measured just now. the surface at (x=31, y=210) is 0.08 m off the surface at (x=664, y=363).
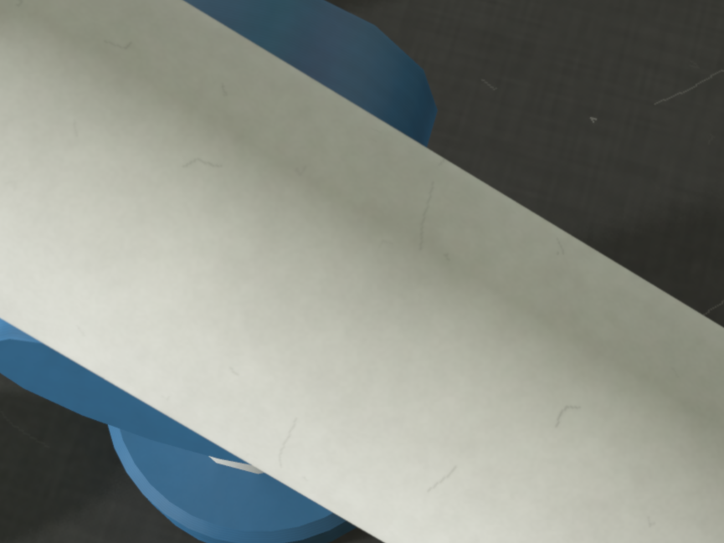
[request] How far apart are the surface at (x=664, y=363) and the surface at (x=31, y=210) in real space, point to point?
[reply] 0.08 m
